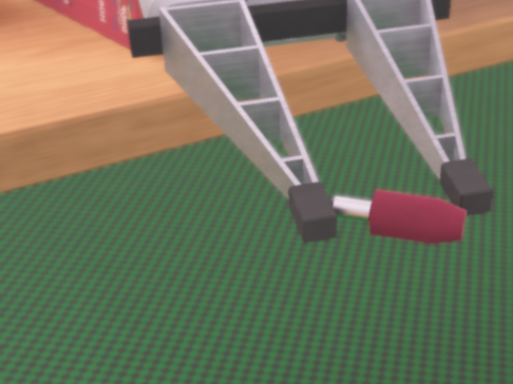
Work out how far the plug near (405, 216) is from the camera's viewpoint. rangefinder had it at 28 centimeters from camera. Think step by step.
Depth = 28.0 cm (given)
Answer: 28.0 cm
